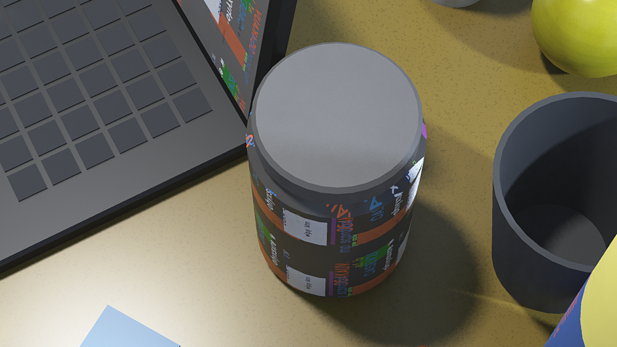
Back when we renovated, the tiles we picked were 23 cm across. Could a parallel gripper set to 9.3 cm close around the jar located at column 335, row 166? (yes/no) Yes.
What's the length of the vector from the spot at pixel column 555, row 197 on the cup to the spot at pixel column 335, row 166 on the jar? In the real scene, the spot at pixel column 555, row 197 on the cup and the spot at pixel column 335, row 166 on the jar are separated by 17 cm, point to point.
